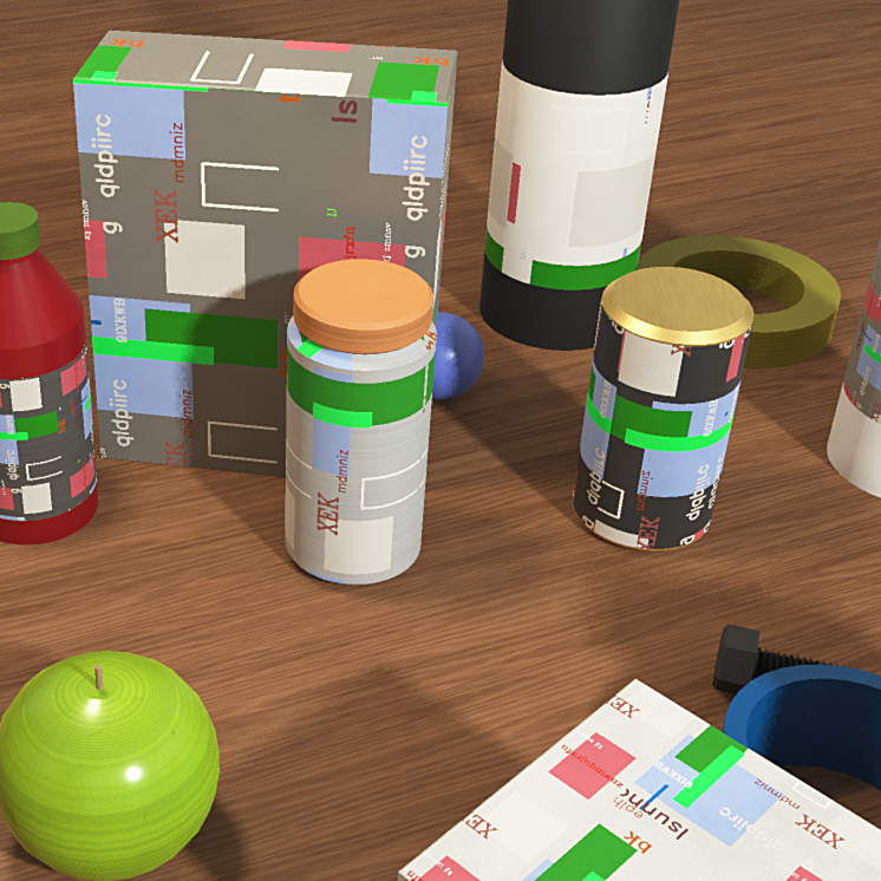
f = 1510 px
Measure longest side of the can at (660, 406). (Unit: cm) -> Looks like 13 cm.
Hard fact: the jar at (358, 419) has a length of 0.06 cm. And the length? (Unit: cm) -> 0.06 cm can't be right. It looks like about 15 cm.
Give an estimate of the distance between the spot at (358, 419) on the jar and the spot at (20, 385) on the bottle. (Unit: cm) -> Roughly 15 cm in a straight line.
